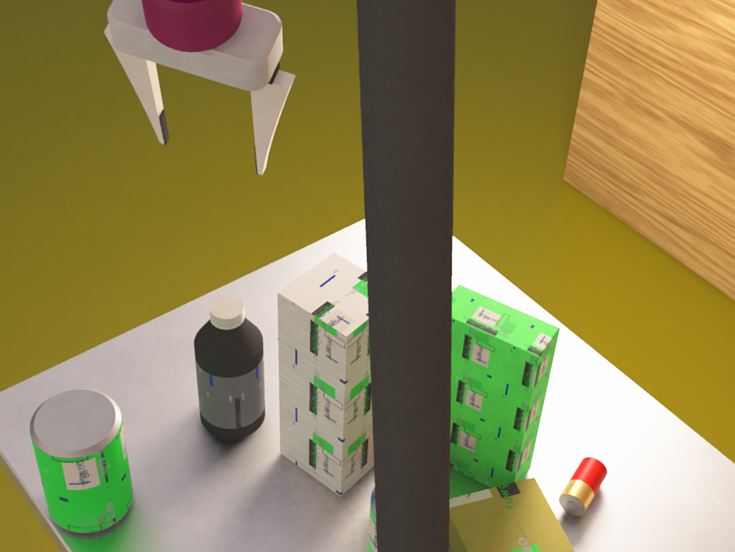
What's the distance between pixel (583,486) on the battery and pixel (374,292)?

54.7 cm

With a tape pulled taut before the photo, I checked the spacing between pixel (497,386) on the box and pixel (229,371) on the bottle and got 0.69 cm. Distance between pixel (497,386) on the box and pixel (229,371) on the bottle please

Roughly 23.5 cm. The 0.69 cm figure must have the wrong number or unit.

